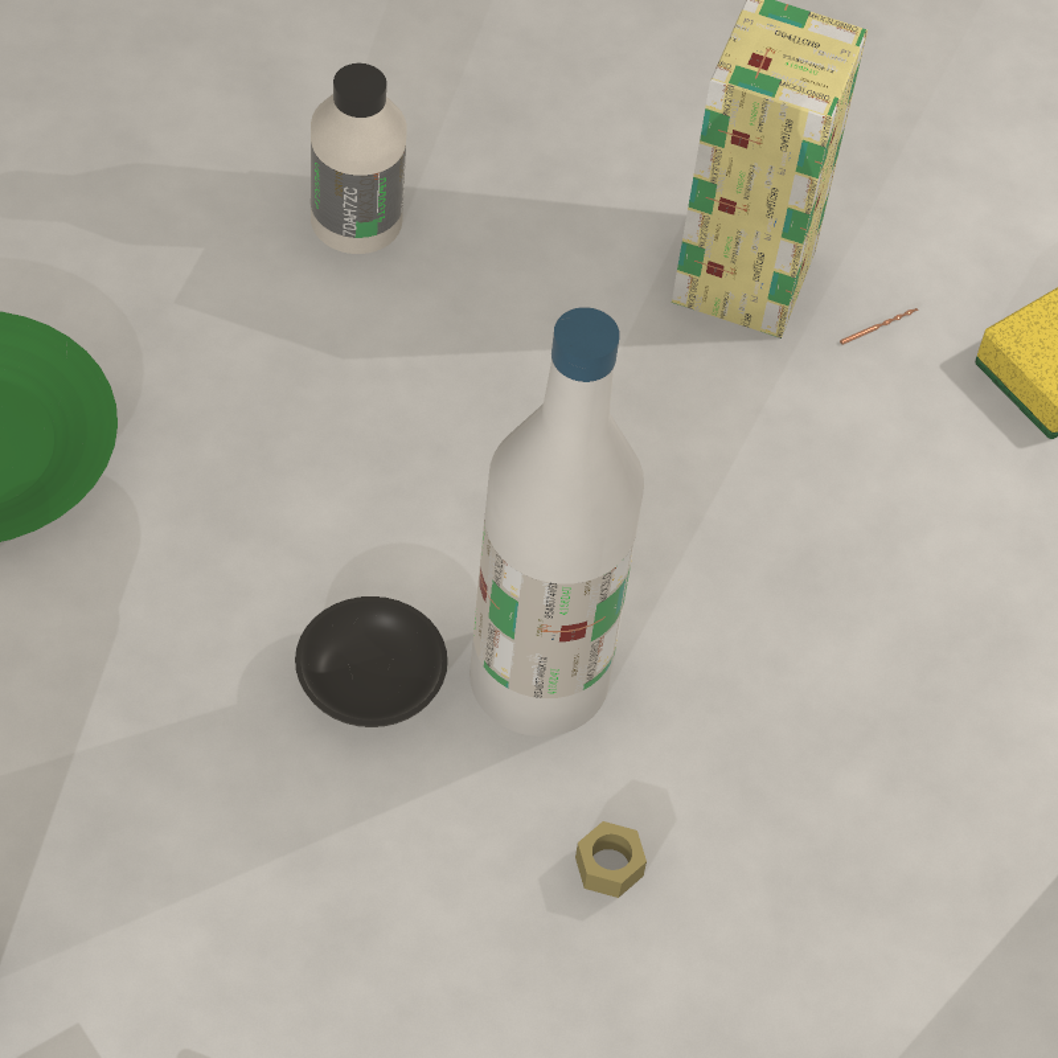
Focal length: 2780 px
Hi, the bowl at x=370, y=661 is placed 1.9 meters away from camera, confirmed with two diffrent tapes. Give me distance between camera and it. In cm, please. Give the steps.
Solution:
Distance ≈ 190.0 cm (as stated)
There's nothing to calculate: the depth is 190.0 cm.
